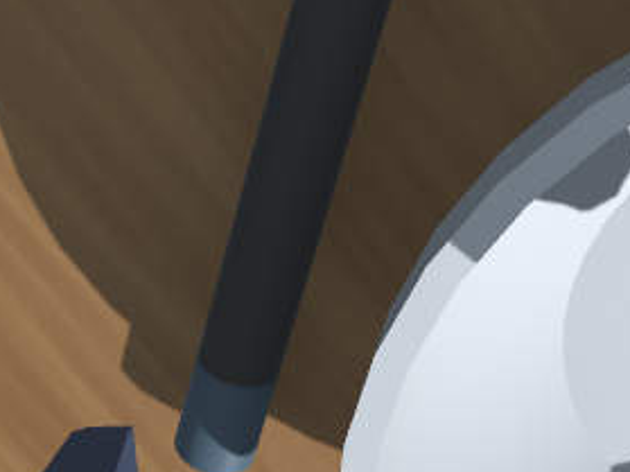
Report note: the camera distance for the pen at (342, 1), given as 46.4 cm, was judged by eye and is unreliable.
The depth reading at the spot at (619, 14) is 12.3 cm.
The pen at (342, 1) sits 11.5 cm from the camera.
